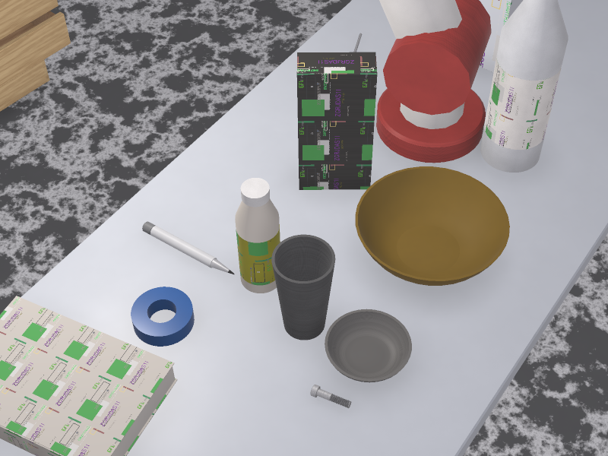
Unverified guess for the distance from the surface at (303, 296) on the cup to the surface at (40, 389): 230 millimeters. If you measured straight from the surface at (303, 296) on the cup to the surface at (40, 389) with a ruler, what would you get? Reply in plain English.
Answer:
Between the surface at (303, 296) on the cup and the surface at (40, 389), the distance is 283 millimeters.
